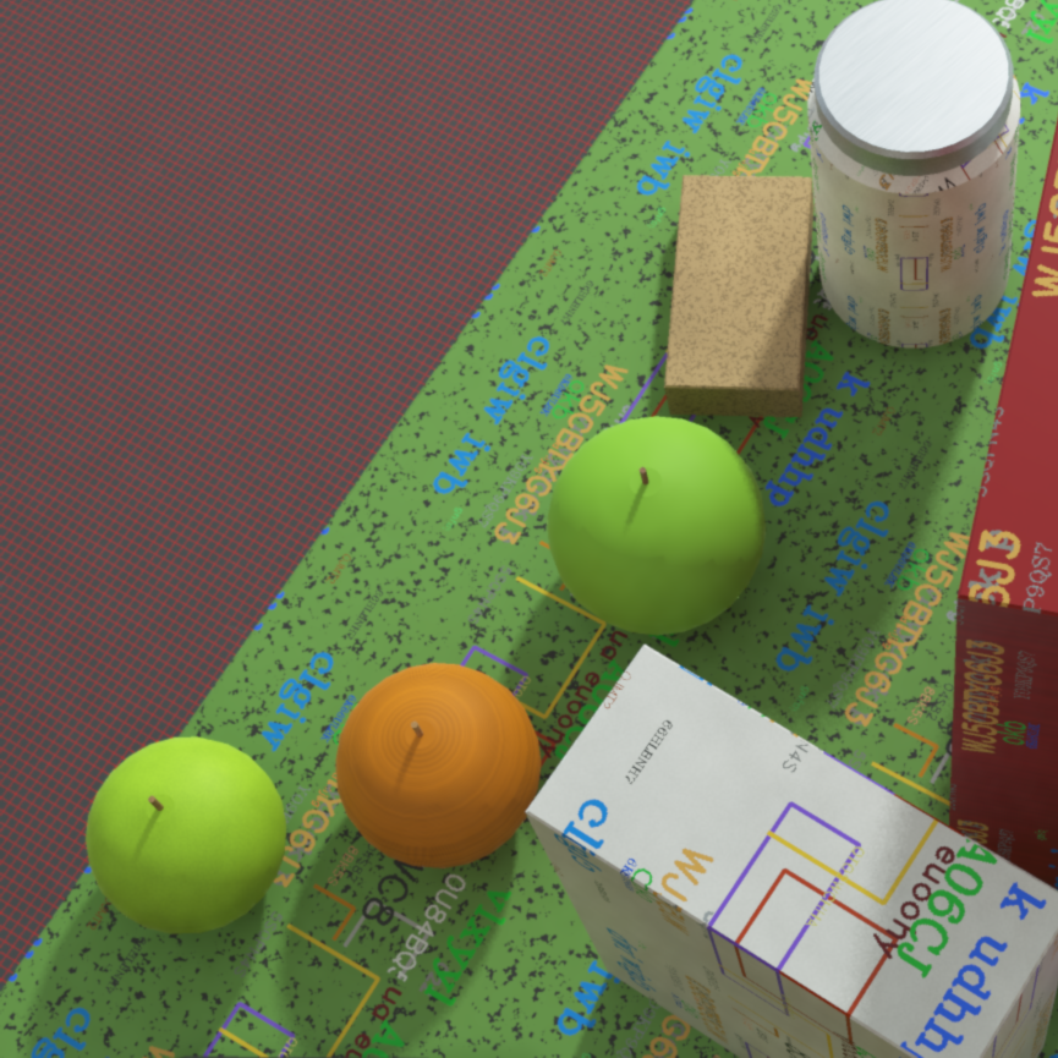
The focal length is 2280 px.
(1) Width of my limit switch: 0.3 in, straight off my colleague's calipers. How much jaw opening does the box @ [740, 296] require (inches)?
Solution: Probably around 2.2 in.
